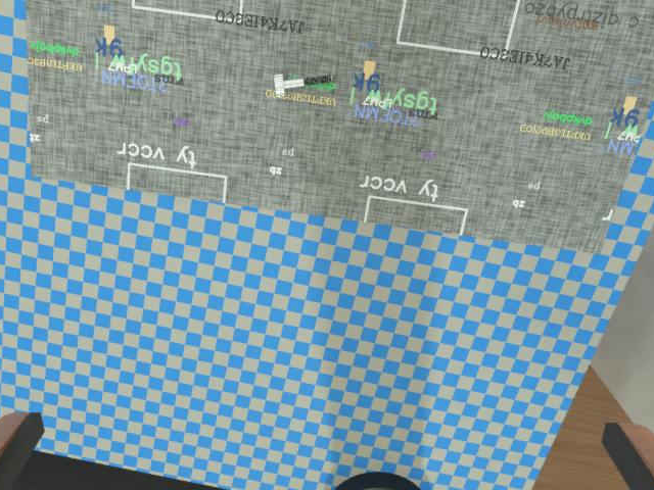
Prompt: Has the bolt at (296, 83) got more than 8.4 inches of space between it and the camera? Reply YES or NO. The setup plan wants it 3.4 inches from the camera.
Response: YES

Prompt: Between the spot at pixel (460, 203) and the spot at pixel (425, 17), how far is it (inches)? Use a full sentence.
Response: The Euclidean distance from the spot at pixel (425, 17) to the spot at pixel (460, 203) measures 4.9 inches.

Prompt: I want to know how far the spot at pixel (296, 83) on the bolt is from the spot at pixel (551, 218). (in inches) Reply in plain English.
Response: Straight-line distance, the spot at pixel (296, 83) on the bolt to the spot at pixel (551, 218): 7.9 inches.

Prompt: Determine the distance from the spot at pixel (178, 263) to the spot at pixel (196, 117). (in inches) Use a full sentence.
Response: Between the spot at pixel (178, 263) and the spot at pixel (196, 117), the distance is 4.3 inches.

